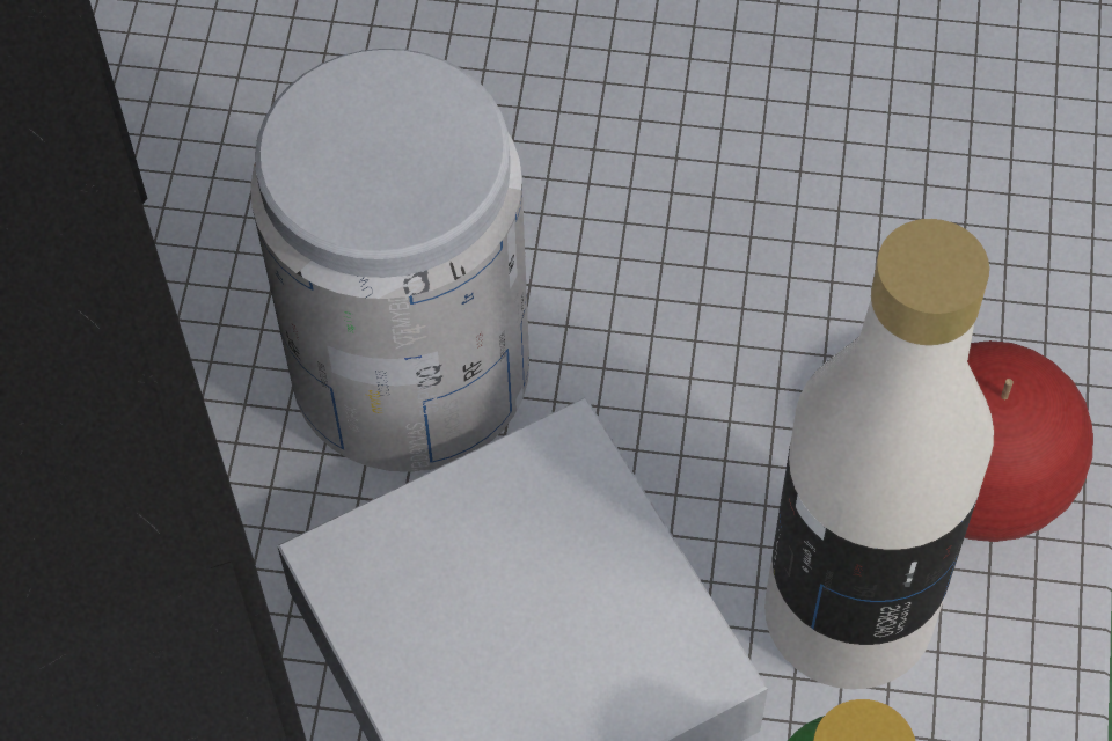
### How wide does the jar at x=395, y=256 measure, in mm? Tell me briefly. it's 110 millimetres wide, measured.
110 mm wide.

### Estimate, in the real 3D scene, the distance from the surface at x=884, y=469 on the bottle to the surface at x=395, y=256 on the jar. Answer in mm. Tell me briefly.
Straight line: 214 mm.

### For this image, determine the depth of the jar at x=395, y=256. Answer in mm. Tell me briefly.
953 mm.

